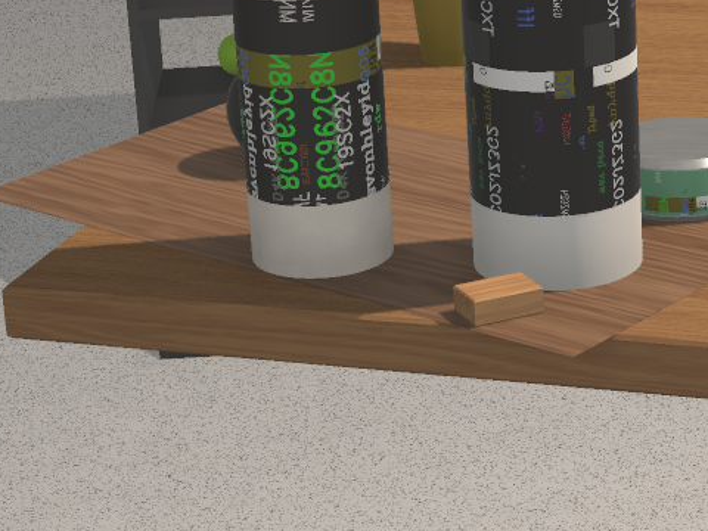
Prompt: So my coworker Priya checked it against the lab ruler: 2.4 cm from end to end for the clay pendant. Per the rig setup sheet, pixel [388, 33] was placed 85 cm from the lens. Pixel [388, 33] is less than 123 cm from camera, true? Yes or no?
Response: Yes

